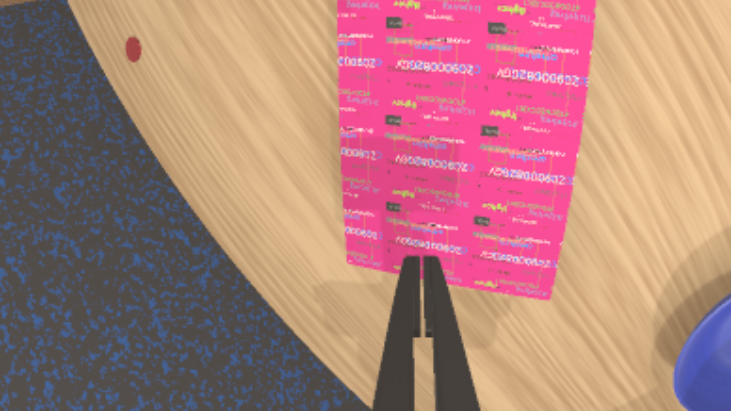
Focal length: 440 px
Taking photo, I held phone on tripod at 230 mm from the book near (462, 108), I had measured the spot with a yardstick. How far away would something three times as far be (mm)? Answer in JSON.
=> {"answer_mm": 690}
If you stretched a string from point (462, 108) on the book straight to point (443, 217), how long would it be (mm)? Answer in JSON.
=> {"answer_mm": 70}
